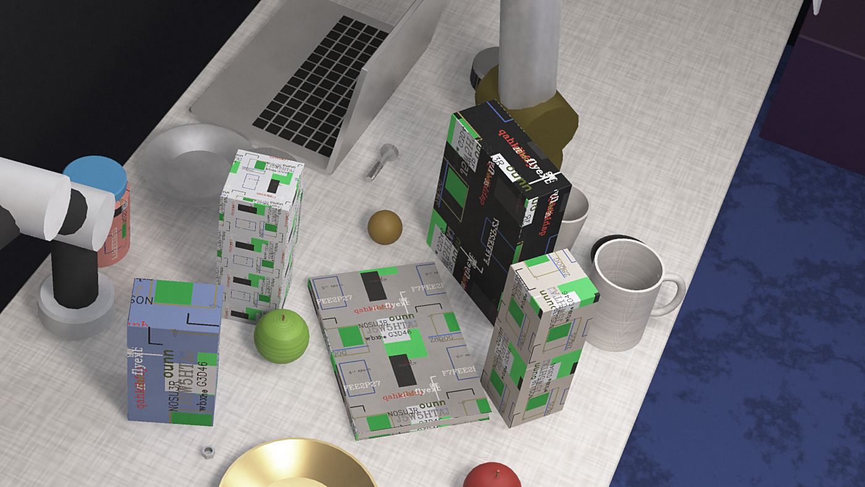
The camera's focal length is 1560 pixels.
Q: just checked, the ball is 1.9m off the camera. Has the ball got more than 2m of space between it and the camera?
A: No
